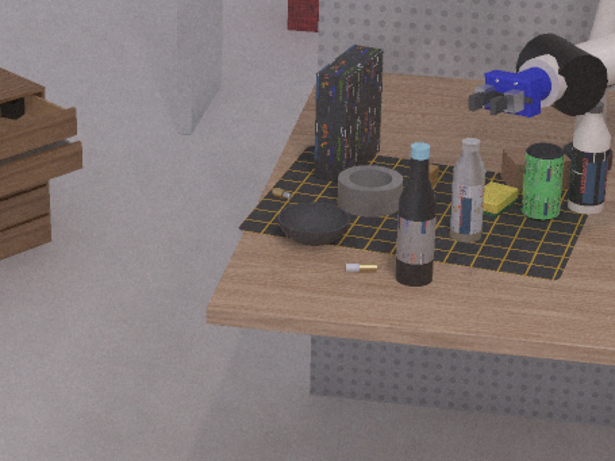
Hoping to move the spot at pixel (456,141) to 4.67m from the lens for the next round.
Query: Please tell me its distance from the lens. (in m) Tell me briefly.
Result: Somewhere near 3.47m.
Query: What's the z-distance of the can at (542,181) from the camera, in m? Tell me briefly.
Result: The camera is 3.12m from the can at (542,181).
